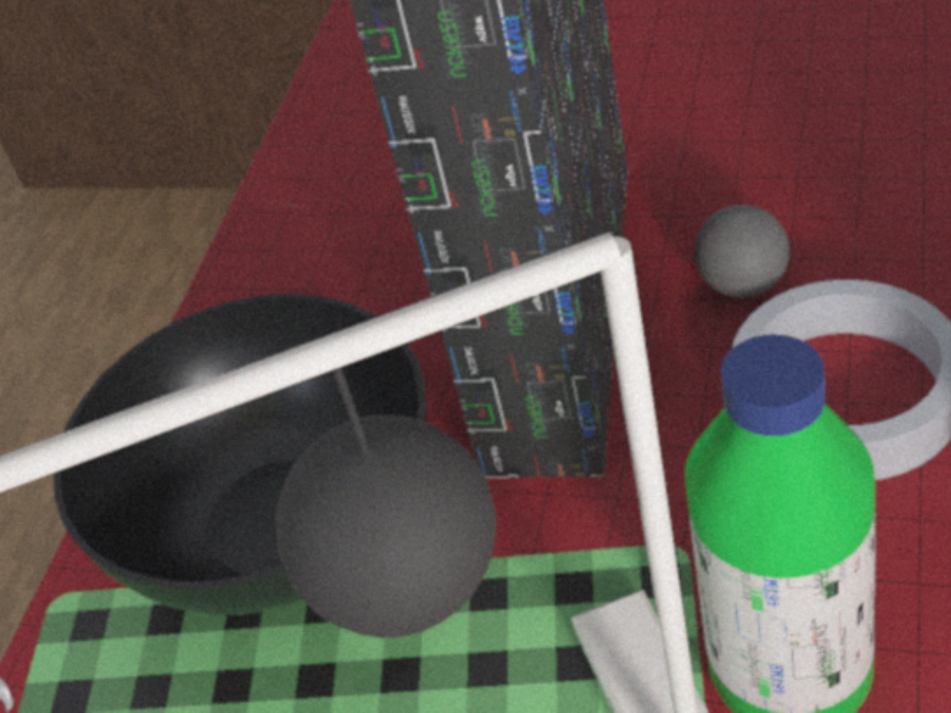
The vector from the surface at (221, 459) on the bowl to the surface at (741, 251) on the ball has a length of 25.4 cm.
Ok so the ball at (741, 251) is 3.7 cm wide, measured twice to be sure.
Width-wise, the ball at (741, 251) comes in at 3.7 cm.
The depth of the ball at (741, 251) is 59.7 cm.
